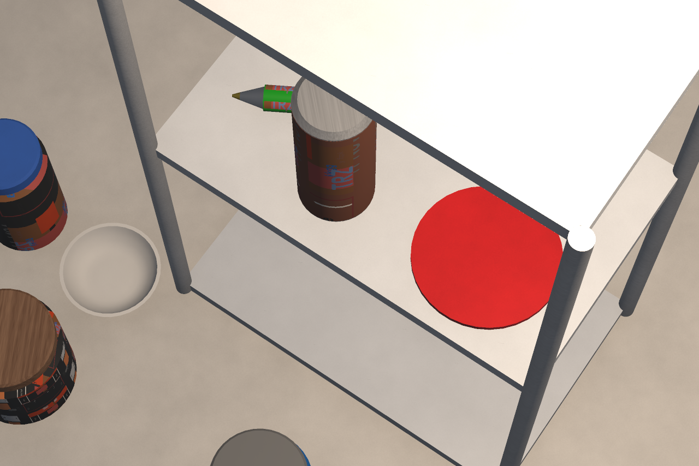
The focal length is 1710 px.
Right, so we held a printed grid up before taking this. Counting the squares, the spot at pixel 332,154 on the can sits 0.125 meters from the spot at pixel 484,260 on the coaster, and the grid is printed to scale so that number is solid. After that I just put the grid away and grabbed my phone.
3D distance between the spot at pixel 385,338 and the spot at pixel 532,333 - 0.244 meters
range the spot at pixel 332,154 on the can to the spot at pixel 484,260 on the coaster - 0.125 meters
